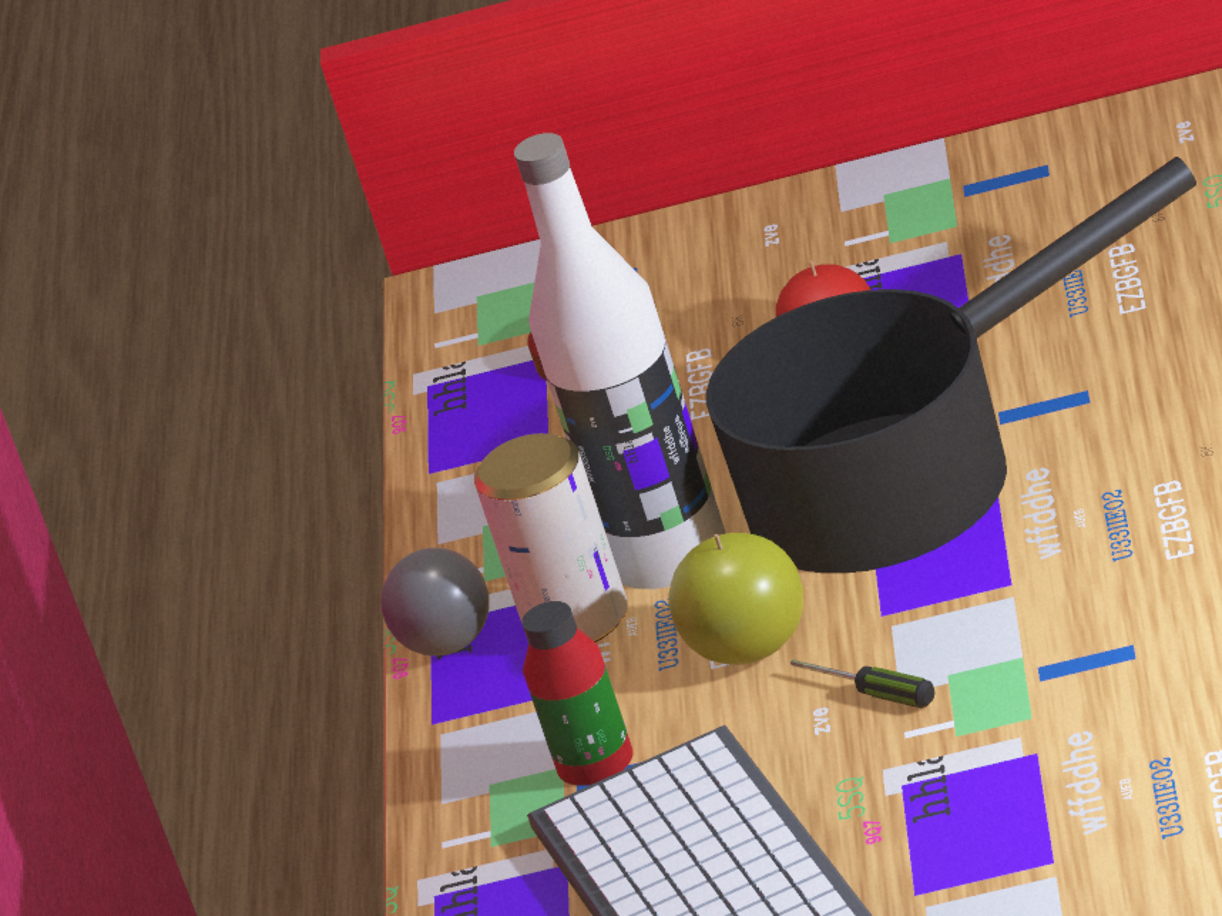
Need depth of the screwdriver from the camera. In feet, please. Around 12 feet
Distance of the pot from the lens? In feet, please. Around 12.8 feet
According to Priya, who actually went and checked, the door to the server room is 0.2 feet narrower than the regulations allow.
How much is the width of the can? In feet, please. Around 0.2 feet
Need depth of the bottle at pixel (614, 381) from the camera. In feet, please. Around 12.3 feet
